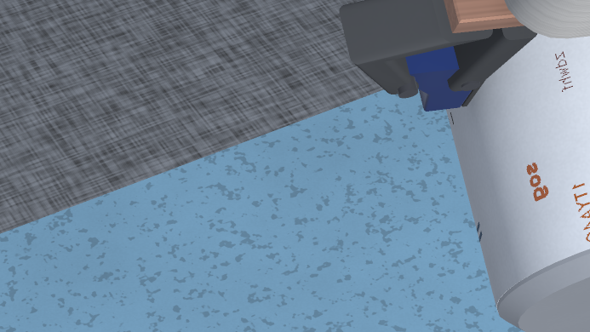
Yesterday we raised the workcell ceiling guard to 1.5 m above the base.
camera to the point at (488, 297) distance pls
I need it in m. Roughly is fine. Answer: 0.59
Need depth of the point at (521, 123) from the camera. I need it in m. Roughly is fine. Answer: 0.43
